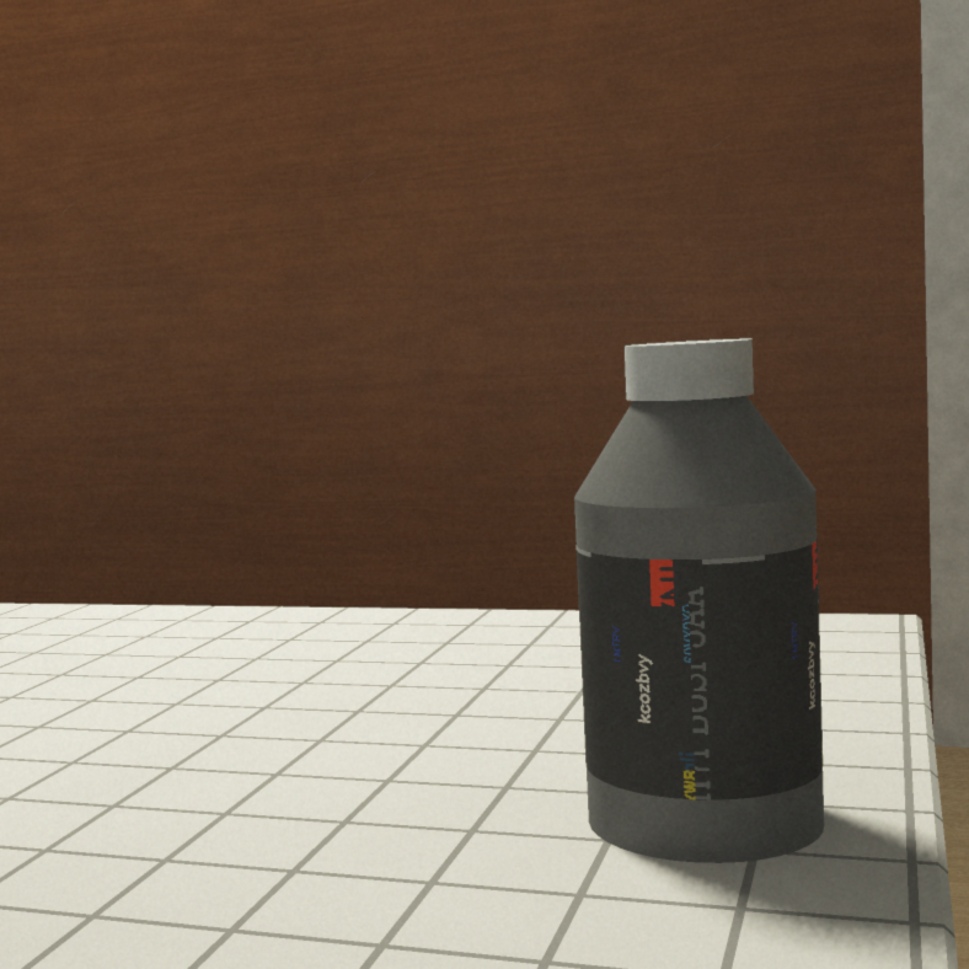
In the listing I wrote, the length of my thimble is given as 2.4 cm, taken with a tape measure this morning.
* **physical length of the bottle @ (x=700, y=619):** 12 cm
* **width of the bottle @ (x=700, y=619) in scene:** 5.5 cm
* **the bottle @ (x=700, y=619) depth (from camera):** 32.2 cm
